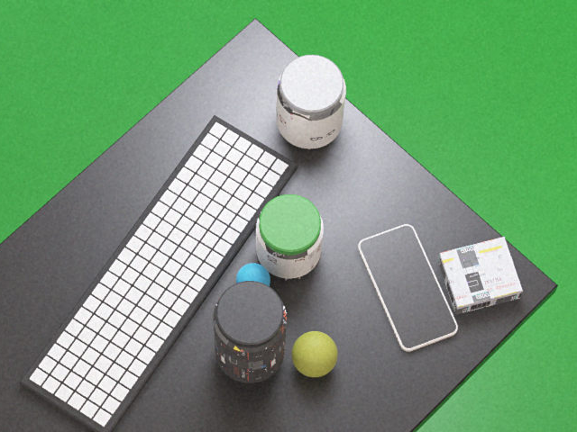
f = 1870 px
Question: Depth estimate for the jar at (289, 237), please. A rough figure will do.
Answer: 2.3 metres

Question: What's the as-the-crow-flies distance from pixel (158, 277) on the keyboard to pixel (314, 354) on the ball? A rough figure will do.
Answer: 0.2 metres

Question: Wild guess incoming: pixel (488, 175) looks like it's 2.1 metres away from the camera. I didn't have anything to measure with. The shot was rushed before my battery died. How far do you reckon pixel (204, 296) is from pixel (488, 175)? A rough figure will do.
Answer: 1.1 metres

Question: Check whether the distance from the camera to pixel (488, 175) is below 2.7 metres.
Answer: no

